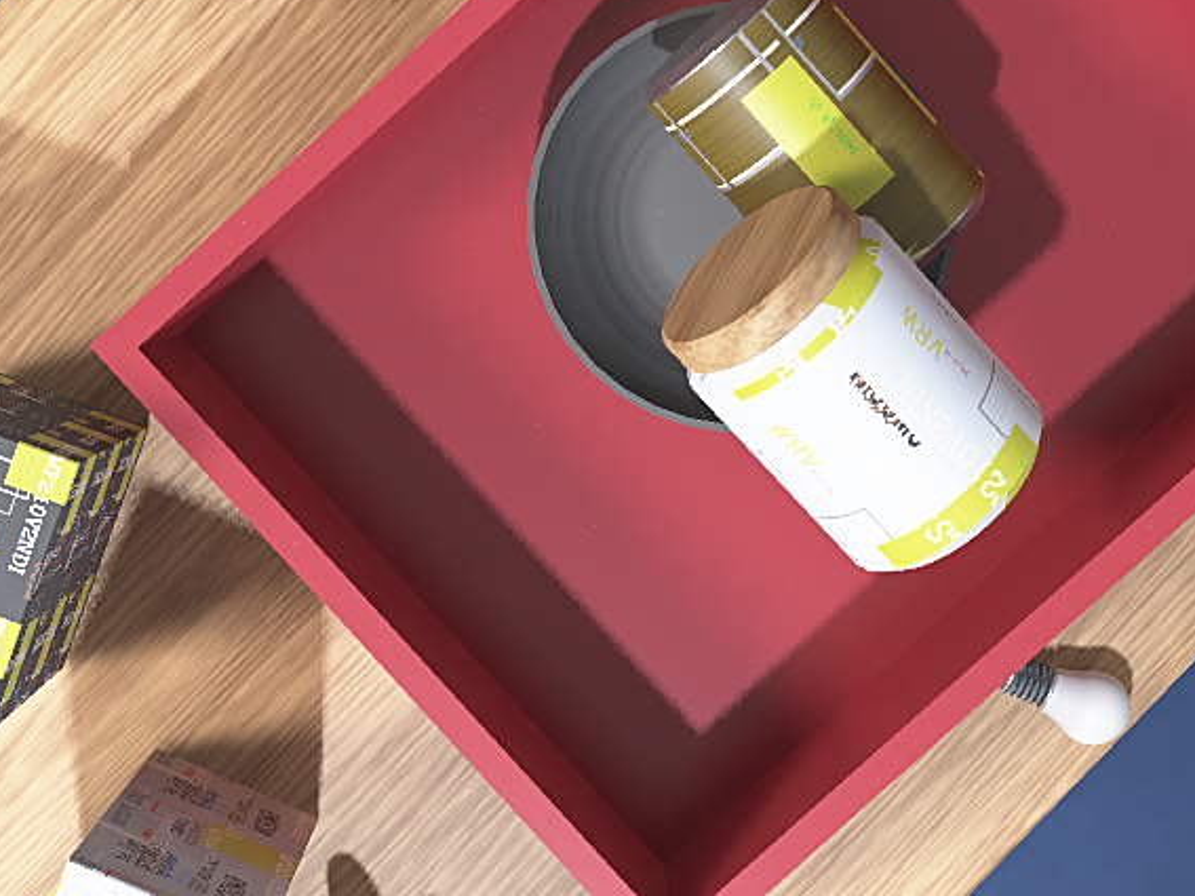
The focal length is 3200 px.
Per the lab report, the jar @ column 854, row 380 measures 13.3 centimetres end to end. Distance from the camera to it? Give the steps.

Physical span = 13.3 cm (as stated)
Endpoints: (722, 239), (987, 522)
Span in the image = √((987 − 722)² + (522 − 239)²) = 388 px
Distance = focal length × physical span / span in the image = 3200 × 13.3 / 388 = 109.7 cm
